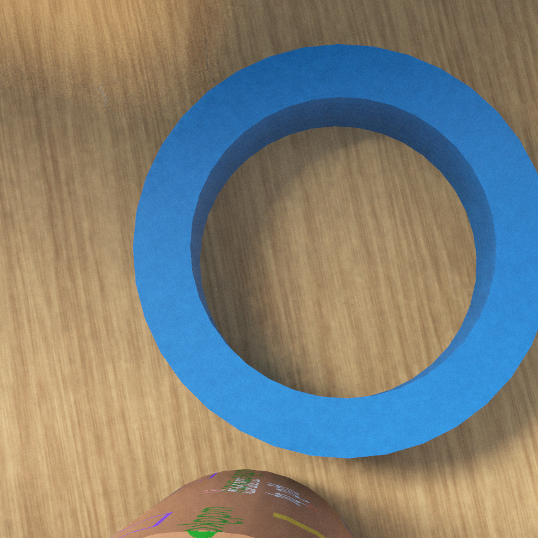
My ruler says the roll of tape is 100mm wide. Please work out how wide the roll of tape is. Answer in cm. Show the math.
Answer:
Actual size ≈ 10.0 cm (your figure)
So the width is 10.0 cm.
